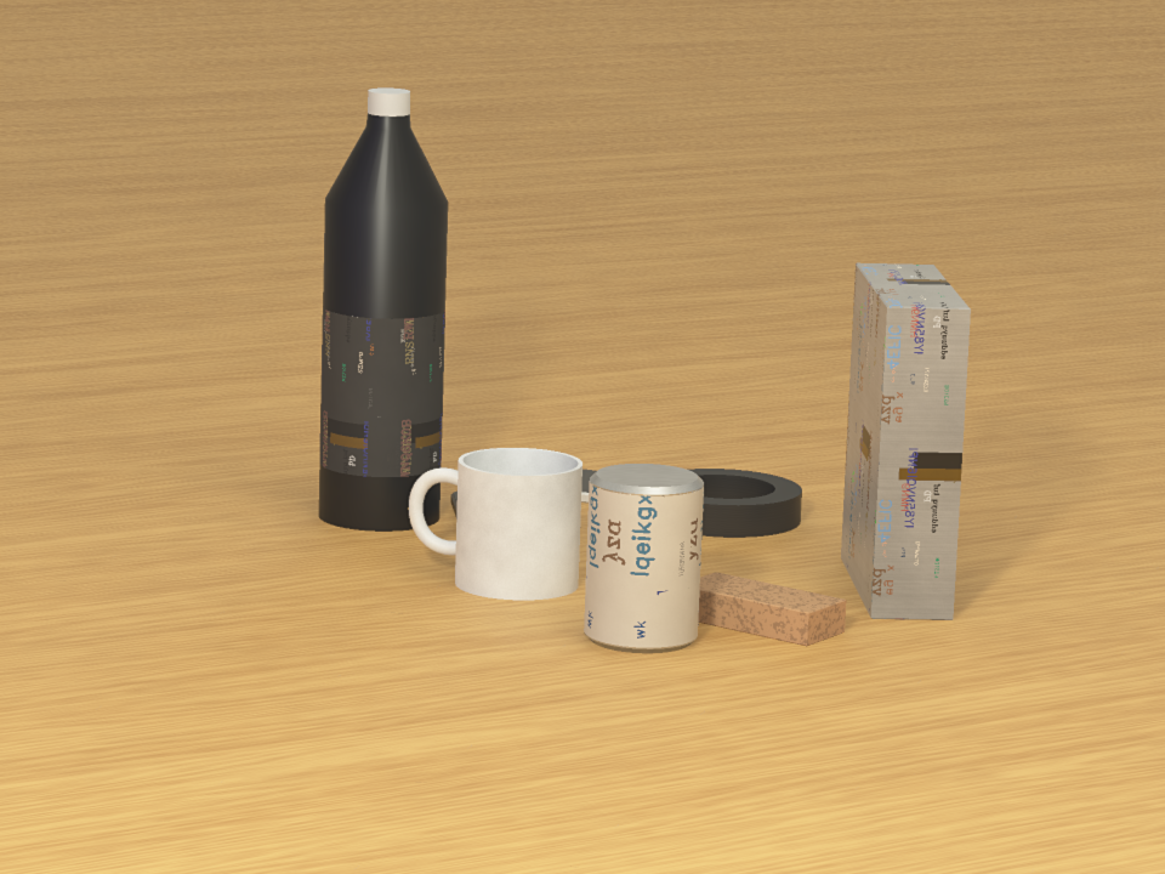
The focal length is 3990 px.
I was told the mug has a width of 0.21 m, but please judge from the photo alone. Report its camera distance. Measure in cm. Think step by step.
Actual size ~ 12.1 cm
Edge pixels: (411, 523), (579, 523)
Size in the image = 579 - 411 = 168 px
Distance = focal length * actual size / size in the image = 3990 * 12.1 / 168 = 287.4 cm
